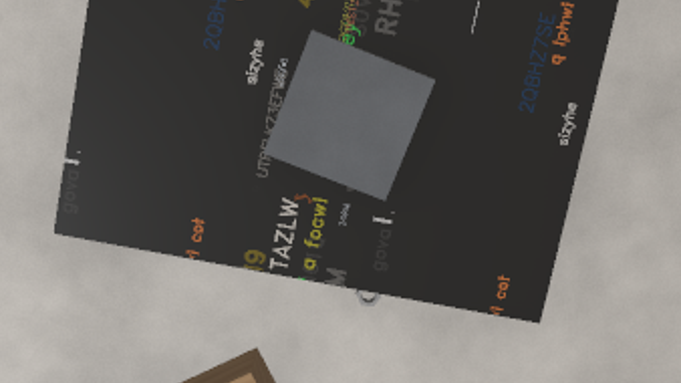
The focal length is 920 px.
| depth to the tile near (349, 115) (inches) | 14.5 |
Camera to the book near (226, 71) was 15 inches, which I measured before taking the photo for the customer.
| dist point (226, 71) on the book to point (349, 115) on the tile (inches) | 2.1 |
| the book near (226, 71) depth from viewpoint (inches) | 15 |
